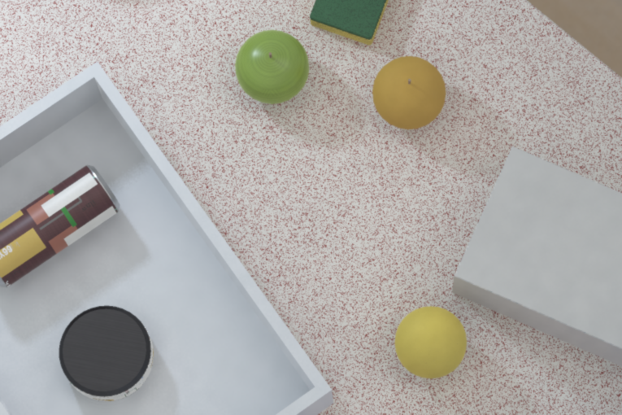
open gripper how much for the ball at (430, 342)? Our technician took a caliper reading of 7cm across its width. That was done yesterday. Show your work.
True size = 7.0 cm (given)
No estimate is needed, so the answer is 7.0 cm.
